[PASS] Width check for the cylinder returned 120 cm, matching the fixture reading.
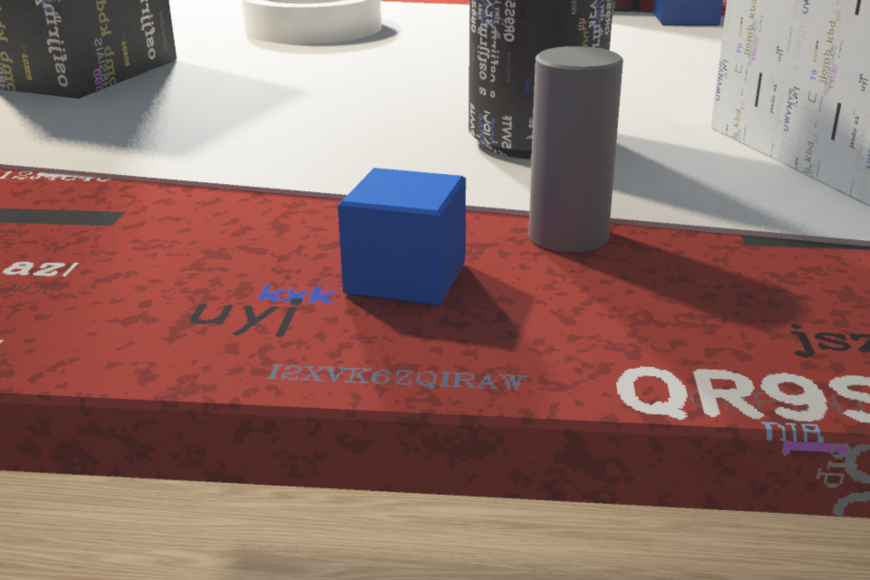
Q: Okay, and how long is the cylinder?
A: Maybe 7.2 cm.
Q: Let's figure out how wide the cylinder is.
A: That 120 cm doesn't fit this picture. I'd estimate 2.9 cm.
